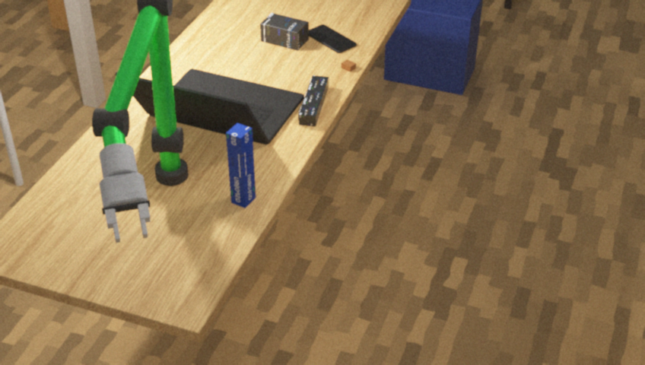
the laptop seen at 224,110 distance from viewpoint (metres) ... 2.3
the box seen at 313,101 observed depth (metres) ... 2.52
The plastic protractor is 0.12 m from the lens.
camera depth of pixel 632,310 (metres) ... 2.94
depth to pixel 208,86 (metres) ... 2.62
